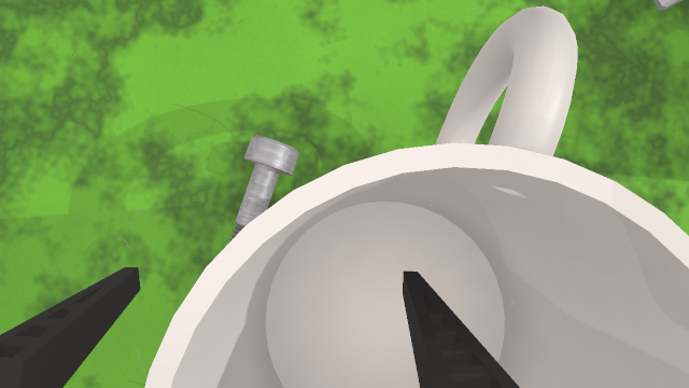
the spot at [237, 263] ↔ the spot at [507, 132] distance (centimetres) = 4.5
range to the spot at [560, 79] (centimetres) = 7.7
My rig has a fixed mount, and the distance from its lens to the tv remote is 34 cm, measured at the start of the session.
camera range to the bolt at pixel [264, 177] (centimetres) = 15.2
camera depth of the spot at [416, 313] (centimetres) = 9.8
